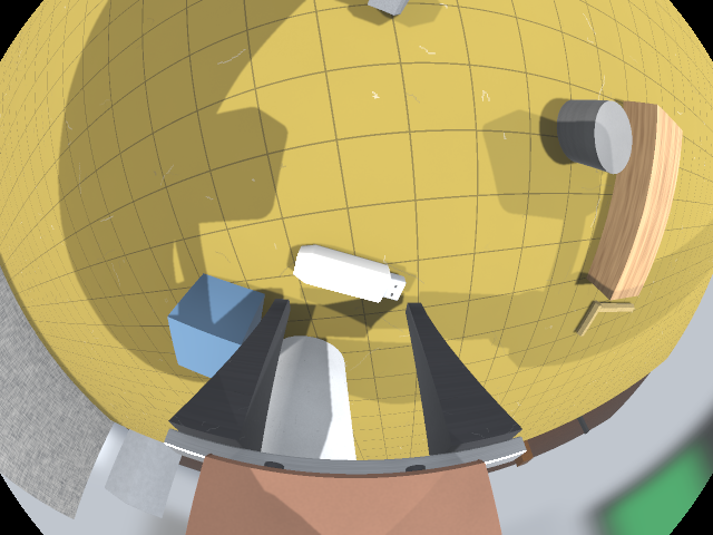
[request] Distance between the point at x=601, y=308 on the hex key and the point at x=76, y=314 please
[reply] 18.9 in
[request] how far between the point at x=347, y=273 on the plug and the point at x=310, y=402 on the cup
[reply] 2.3 in
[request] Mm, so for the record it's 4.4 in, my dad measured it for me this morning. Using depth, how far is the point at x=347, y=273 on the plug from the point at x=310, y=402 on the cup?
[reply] 4.4 in
